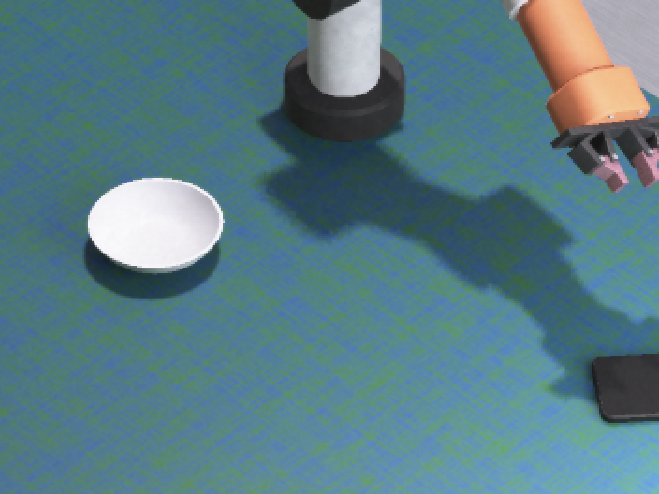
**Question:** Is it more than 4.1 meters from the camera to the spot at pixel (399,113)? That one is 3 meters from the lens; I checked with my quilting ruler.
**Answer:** No

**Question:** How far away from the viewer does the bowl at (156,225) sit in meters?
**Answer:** About 2.9 meters

